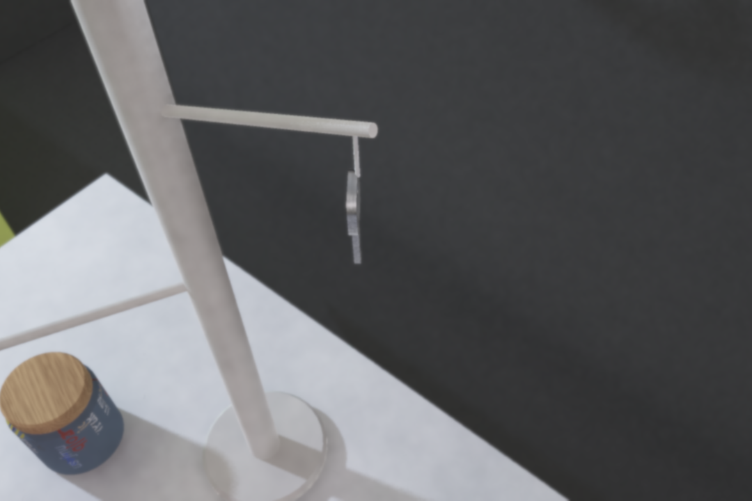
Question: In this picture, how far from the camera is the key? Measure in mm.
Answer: 292 millimeters.

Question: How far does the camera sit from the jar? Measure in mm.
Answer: 569 millimeters.

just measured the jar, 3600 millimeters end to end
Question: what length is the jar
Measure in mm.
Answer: 3600 millimeters can't be right. It looks like about 108 millimeters.

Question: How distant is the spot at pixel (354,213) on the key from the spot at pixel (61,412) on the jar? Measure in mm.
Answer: 396 millimeters.

